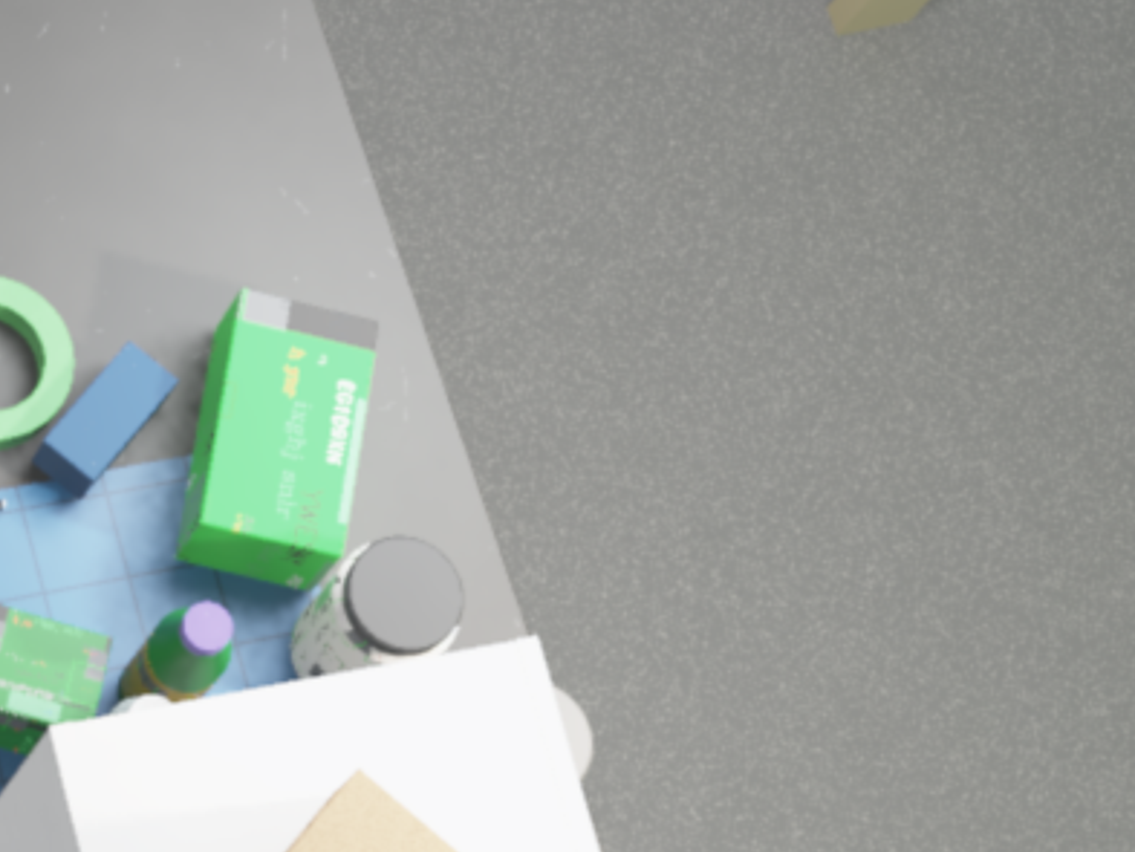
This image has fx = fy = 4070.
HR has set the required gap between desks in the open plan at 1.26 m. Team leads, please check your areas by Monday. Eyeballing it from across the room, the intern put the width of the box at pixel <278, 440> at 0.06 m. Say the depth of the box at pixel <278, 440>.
2.58 m.

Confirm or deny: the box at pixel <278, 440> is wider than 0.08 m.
Yes.

